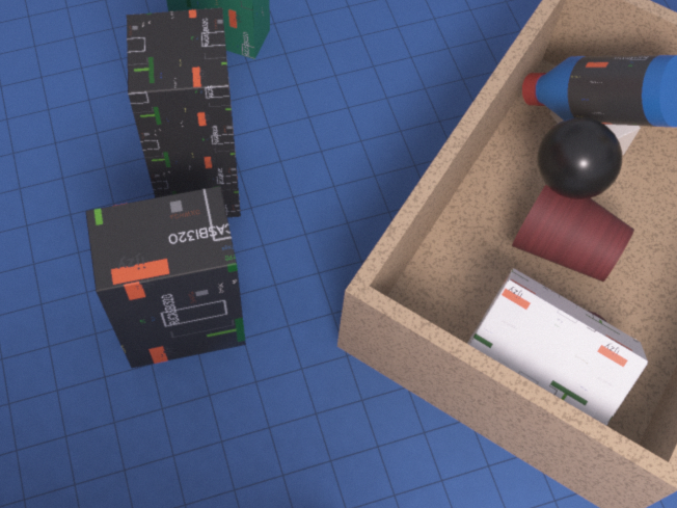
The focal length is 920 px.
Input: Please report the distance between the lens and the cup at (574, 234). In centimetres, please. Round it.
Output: About 77 cm
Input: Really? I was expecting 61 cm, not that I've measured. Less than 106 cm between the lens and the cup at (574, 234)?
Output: Yep
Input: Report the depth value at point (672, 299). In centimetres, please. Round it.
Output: About 82 cm
